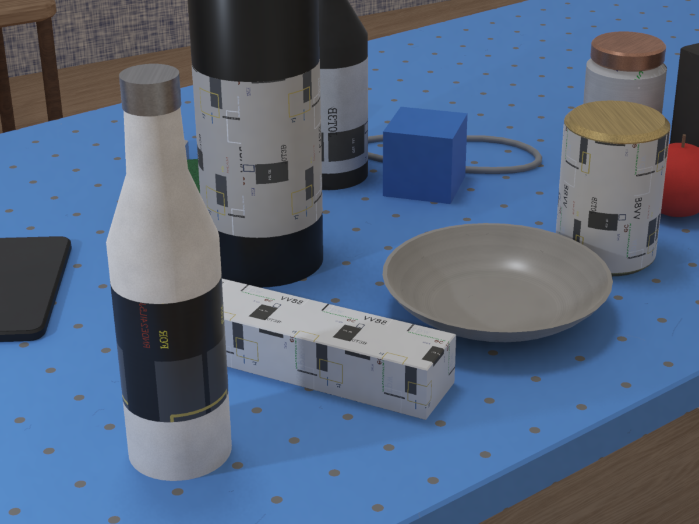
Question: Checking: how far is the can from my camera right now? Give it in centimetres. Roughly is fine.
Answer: 91

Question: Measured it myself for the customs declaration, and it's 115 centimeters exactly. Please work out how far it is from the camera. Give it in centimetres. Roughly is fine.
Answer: 115

